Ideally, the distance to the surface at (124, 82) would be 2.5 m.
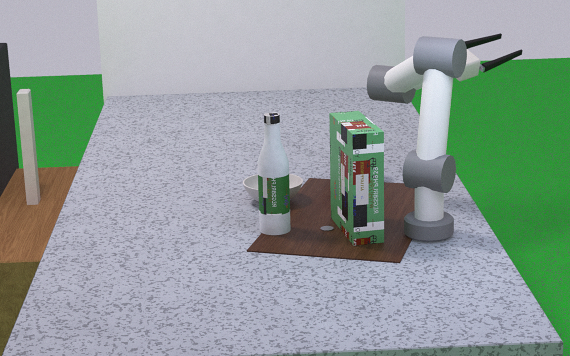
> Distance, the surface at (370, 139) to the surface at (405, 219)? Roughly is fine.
0.2 m.
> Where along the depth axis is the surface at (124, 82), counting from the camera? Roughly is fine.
3.5 m.
